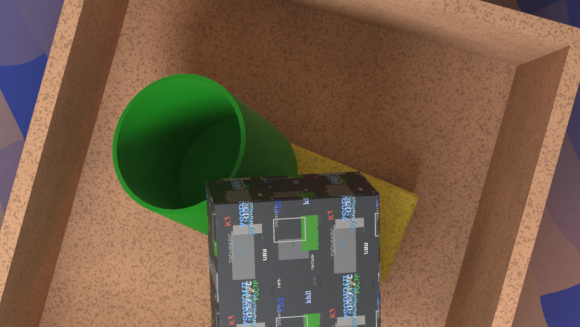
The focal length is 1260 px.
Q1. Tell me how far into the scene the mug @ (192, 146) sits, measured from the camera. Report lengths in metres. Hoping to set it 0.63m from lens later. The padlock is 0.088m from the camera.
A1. Looks like 0.881 metres.

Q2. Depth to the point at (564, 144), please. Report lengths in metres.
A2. Somewhere near 0.901 metres.

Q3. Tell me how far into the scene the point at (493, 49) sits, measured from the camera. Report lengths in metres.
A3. Maybe 0.845 metres.

